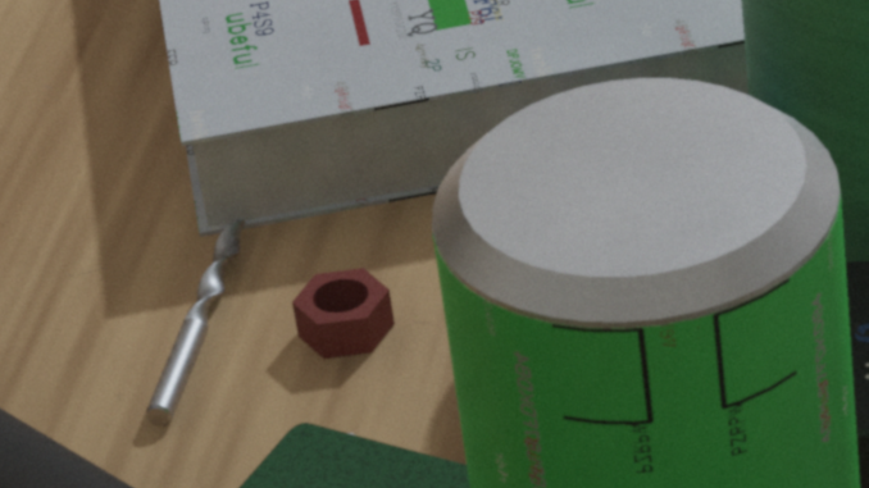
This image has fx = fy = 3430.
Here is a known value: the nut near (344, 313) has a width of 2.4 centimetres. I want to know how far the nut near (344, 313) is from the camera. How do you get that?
True size ~ 2.4 cm, as given
Endpoints: (295, 319), (391, 307)
Size in the image = sqrt((391 - 295)**2 + (319 - 307)**2) = 97 px
Distance = focal length * true size / size in the image = 3430 * 2.4 / 97 = 84.9 cm
